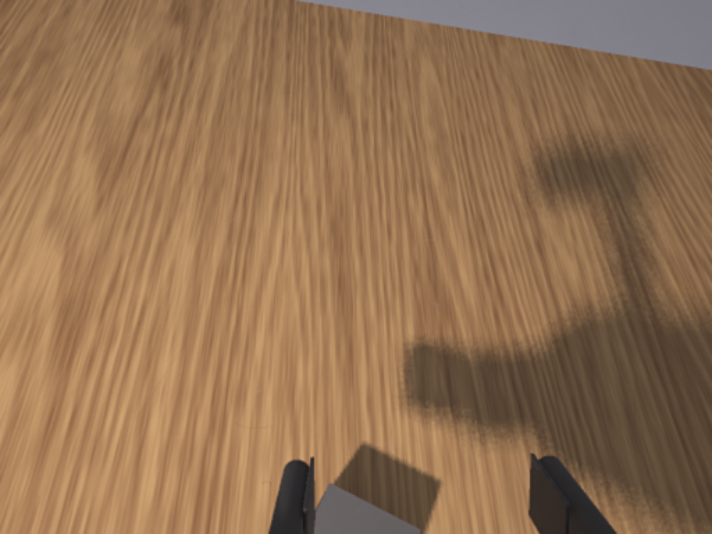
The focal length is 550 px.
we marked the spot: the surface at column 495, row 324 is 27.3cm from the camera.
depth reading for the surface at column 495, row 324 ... 27.3cm
